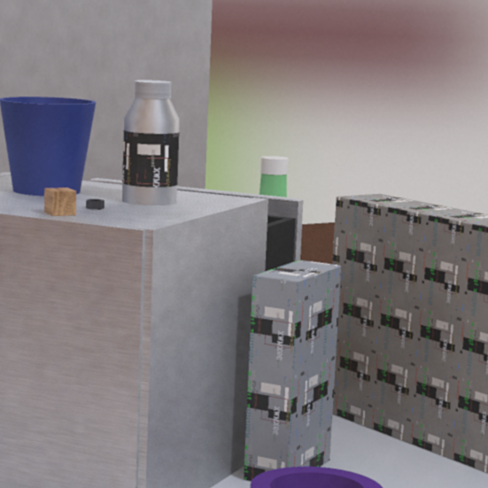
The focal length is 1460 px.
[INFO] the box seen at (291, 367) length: 17 cm
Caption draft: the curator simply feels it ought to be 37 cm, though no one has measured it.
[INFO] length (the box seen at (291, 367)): 17 cm
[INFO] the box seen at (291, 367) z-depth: 121 cm
